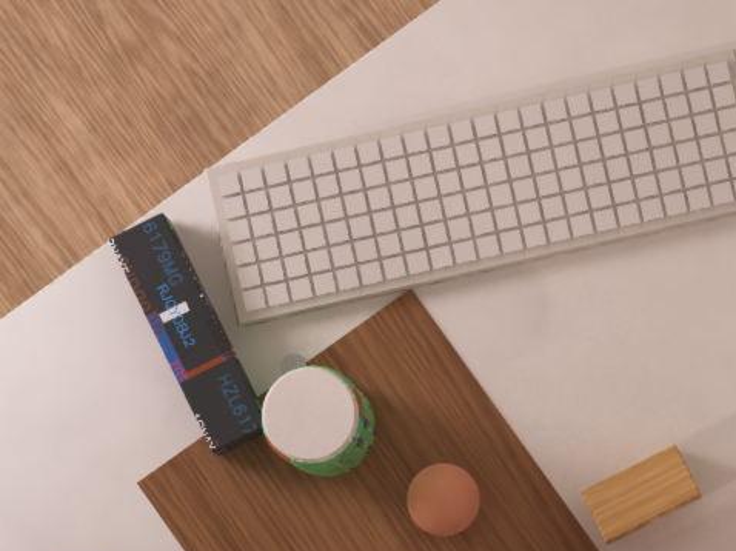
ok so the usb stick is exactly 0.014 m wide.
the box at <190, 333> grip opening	0.05 m
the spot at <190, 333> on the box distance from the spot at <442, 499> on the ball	0.24 m
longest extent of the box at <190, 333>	0.19 m
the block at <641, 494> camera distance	2.39 m
